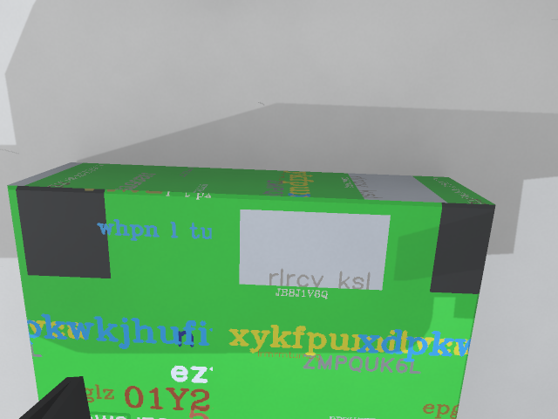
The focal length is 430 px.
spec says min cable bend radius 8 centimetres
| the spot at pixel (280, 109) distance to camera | 12 centimetres |
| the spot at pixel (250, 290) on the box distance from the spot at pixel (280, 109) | 5 centimetres |
